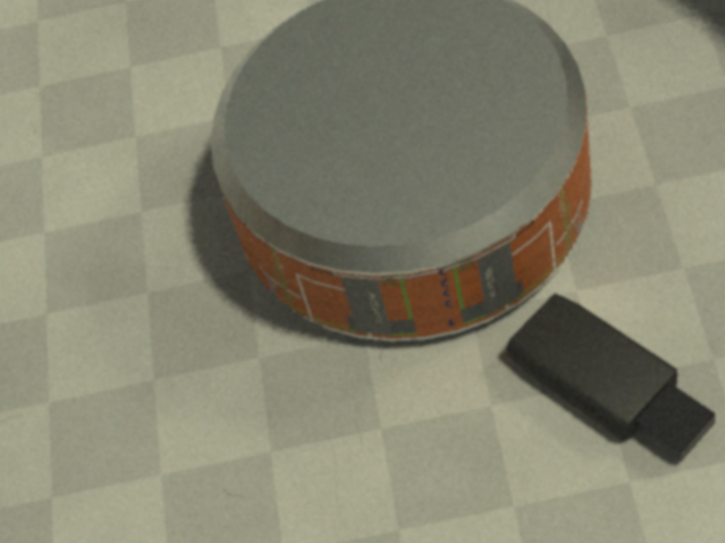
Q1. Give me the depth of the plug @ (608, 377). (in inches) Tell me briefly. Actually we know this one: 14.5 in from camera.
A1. The z-distance from the camera to the plug @ (608, 377) is 14.5 in.

